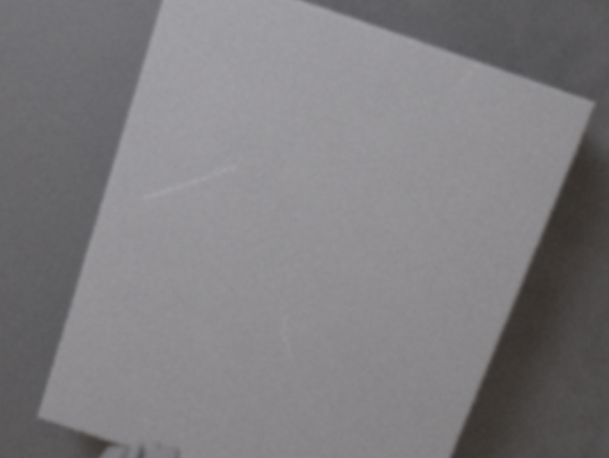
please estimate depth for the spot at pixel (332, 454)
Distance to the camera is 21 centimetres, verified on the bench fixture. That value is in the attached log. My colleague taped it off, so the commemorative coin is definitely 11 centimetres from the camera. 21 centimetres
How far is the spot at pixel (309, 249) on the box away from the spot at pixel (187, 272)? 3 centimetres
